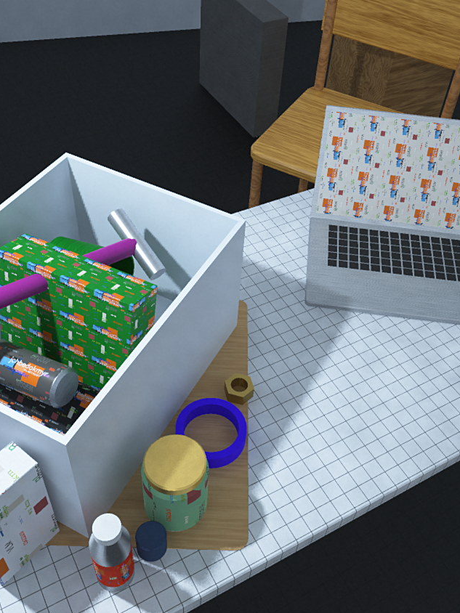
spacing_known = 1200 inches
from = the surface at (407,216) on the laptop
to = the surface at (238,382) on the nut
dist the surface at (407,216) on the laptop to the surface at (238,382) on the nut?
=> I think there's been a mix-up: it looks like 19.3 inches, not 1200 inches.
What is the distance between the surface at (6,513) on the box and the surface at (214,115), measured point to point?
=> about 86.8 inches
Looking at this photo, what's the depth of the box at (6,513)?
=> about 27.6 inches
